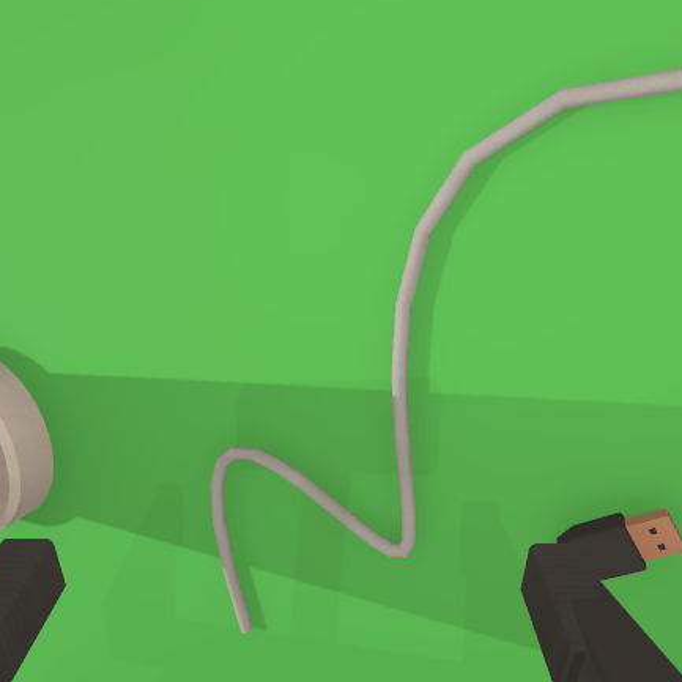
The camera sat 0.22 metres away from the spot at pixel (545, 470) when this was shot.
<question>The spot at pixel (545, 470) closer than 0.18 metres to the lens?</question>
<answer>no</answer>
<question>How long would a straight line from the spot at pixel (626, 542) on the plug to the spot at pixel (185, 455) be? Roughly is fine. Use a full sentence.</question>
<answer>The distance from the spot at pixel (626, 542) on the plug to the spot at pixel (185, 455) is 0.21 metres.</answer>
